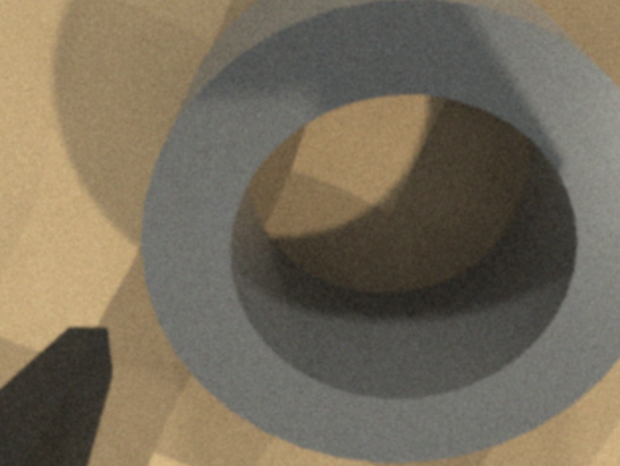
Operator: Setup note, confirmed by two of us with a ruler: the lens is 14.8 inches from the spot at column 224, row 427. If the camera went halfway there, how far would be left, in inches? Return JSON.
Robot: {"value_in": 7.4}
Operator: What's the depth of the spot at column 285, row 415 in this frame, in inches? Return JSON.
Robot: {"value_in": 11.4}
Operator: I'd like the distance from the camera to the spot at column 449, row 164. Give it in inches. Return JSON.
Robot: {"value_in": 12.6}
